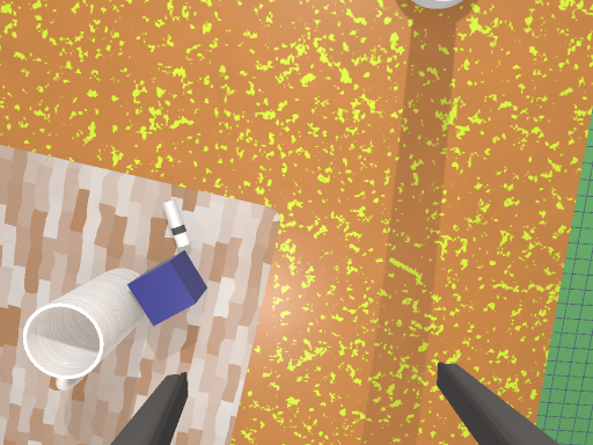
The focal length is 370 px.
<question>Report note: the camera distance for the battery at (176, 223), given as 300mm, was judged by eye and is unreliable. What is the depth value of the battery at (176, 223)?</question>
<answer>392mm</answer>
